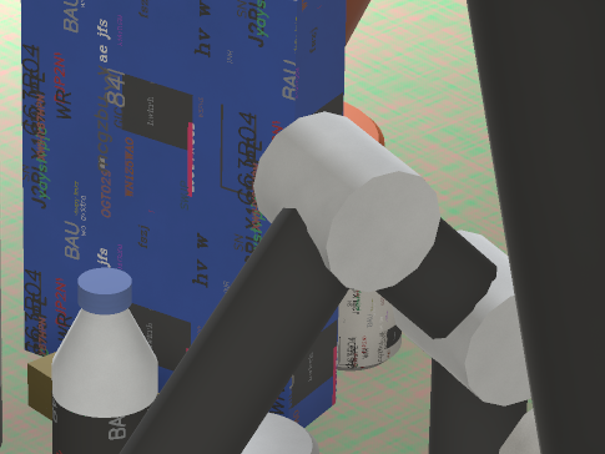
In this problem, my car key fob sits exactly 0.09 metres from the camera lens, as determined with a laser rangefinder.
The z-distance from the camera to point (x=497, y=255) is 2.83 metres.
